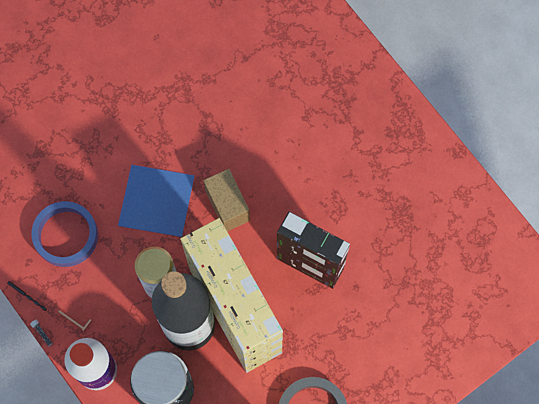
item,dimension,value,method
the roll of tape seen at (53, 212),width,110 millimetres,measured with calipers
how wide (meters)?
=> 0.11 meters
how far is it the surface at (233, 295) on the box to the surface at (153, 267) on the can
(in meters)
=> Straight line: 0.17 meters.
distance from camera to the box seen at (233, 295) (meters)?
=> Depth: 1.9 meters.
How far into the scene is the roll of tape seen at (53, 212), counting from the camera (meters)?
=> That's 2.15 meters.
